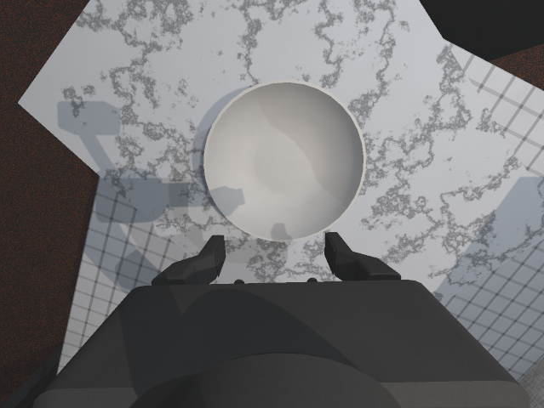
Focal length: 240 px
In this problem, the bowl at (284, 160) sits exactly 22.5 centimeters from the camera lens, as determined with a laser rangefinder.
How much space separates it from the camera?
22.5 centimeters from the camera.

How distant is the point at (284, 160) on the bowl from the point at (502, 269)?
Straight line: 25.8 centimeters.

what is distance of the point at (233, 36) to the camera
That's 19.9 centimeters.

